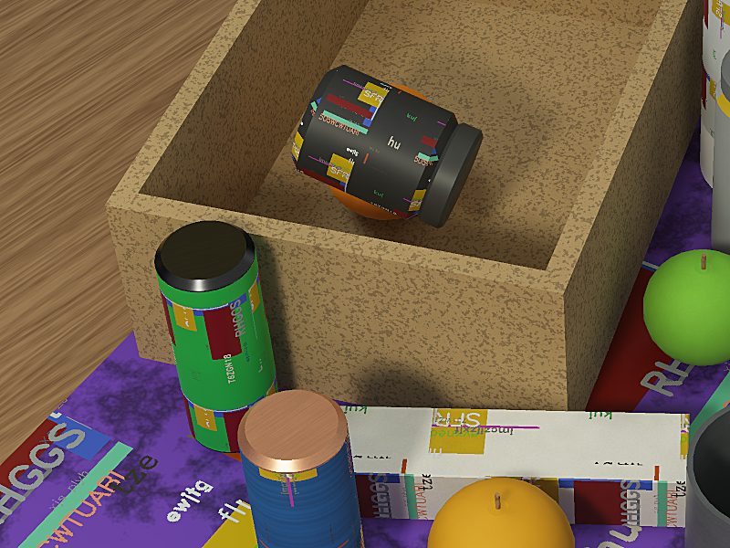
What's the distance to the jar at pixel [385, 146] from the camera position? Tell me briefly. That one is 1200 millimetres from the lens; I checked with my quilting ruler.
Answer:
That's 1200 millimetres.
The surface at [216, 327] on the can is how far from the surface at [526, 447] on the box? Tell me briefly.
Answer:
It comes to 174 millimetres.
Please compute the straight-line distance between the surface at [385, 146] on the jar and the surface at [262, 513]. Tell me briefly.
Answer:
Straight line: 247 millimetres.
